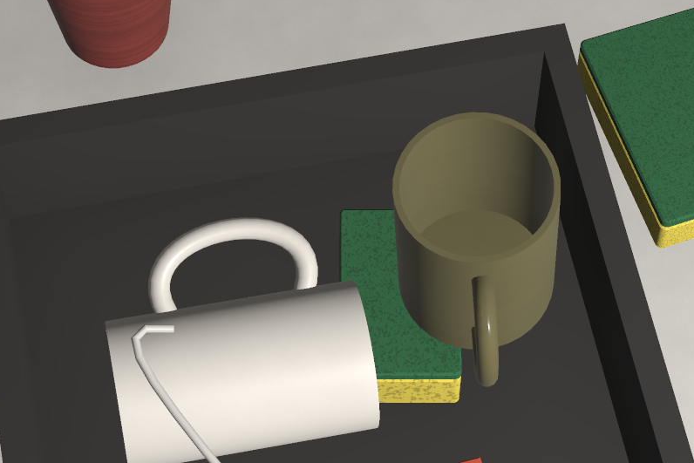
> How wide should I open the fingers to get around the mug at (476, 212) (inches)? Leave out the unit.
2.8
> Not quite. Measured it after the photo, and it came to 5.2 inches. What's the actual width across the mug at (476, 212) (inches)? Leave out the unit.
5.2
